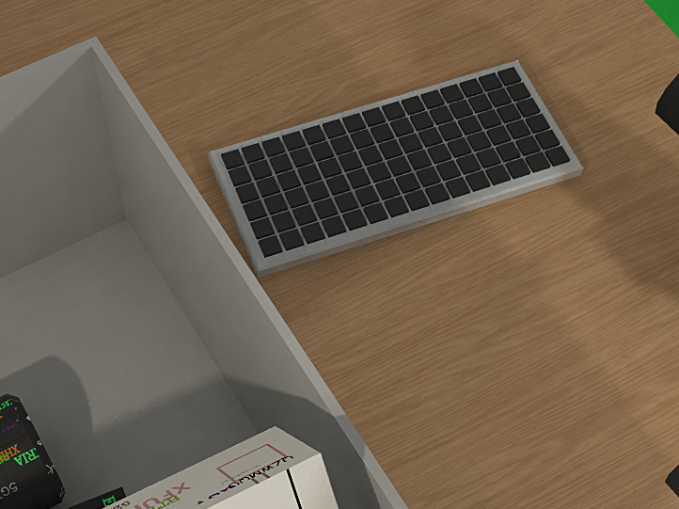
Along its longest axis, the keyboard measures 30 cm.
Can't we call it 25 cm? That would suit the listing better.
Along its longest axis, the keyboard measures 30 cm.
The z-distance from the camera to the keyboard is 100 cm.
